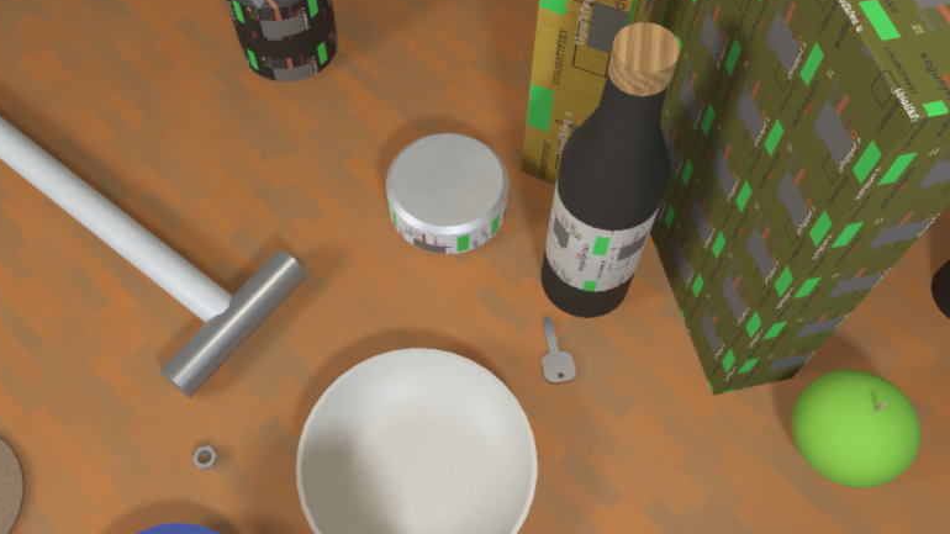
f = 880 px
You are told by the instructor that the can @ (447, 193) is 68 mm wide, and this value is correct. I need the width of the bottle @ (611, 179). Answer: 48 mm
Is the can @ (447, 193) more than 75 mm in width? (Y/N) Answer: N
